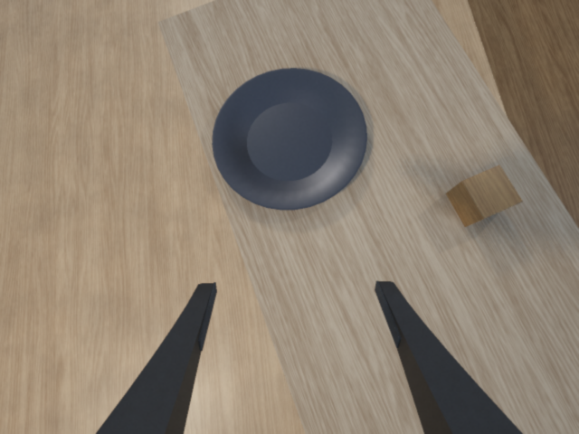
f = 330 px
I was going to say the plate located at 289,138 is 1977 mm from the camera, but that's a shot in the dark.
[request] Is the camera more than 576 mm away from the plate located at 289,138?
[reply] no
